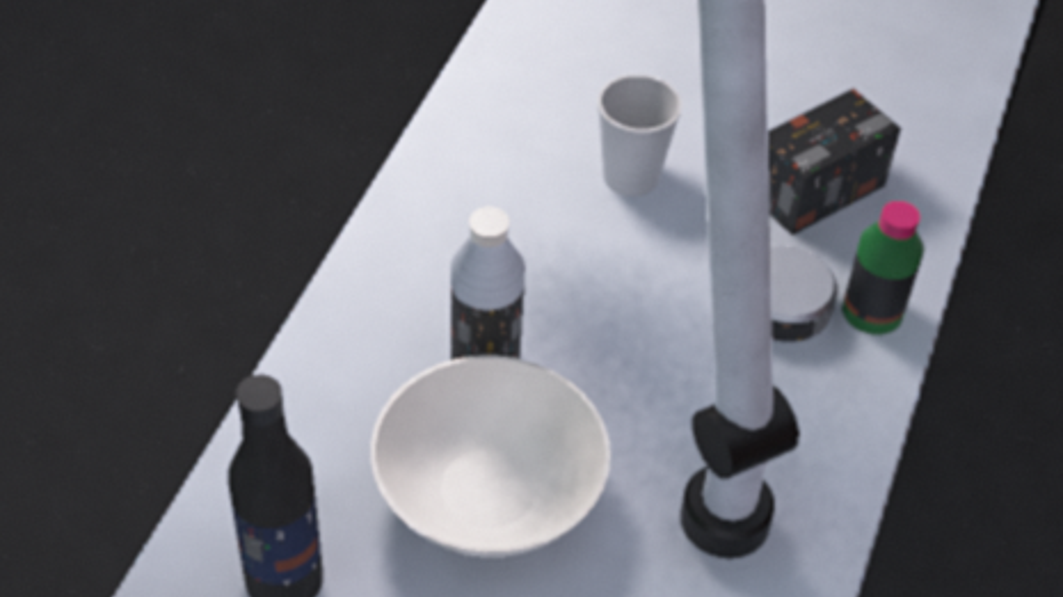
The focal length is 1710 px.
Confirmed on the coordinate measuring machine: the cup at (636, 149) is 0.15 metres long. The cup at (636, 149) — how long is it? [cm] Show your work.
Physical size ≈ 15.0 cm (your figure)
Answer: 15.0 cm
